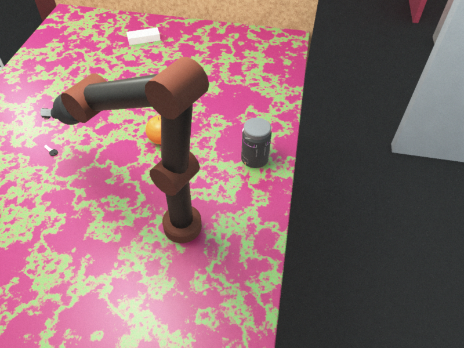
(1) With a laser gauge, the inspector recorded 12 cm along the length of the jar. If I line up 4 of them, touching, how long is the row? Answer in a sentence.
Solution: Going by the figure you gave, it's 48 cm.
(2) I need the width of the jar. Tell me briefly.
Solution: 6.5 cm wide.
